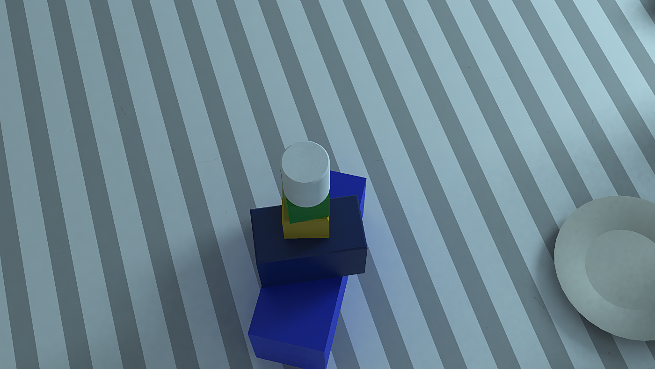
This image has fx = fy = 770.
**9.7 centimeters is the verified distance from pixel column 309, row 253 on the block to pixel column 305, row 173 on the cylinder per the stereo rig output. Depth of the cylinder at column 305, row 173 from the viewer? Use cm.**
47.4

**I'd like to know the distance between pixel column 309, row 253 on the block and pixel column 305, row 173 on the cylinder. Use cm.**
9.7

